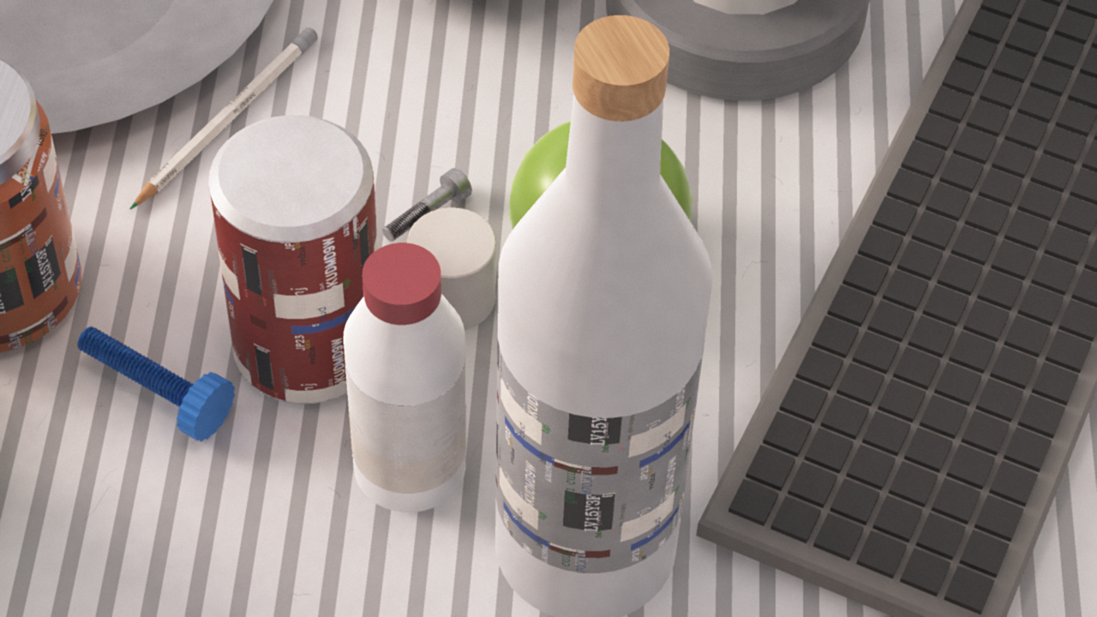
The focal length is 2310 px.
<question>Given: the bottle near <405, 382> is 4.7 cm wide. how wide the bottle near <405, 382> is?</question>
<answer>4.7 cm</answer>
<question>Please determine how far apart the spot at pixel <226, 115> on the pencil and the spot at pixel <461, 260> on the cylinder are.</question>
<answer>16.1 cm</answer>
